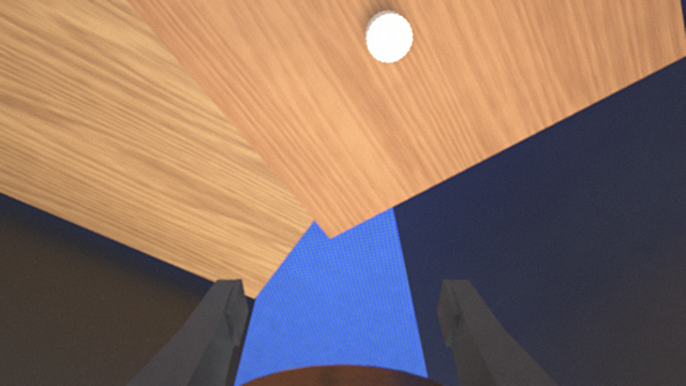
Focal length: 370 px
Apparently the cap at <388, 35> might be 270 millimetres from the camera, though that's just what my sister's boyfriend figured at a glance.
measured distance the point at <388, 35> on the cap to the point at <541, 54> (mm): 166
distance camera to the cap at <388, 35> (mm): 349
